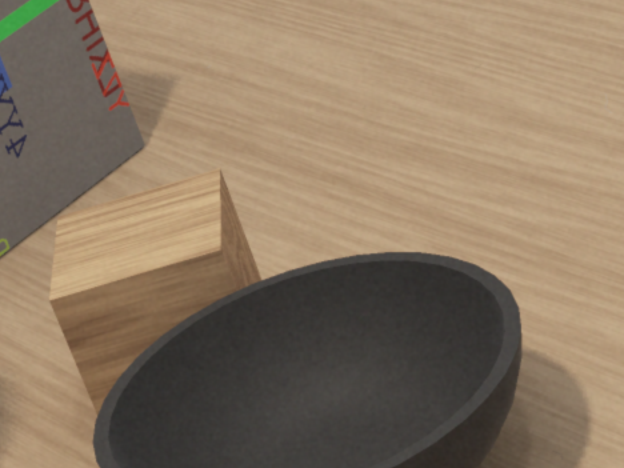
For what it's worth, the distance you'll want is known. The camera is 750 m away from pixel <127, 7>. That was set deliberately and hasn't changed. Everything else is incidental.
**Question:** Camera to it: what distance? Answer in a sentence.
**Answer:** That 750 m doesn't fit this picture. I'd estimate 750 mm.

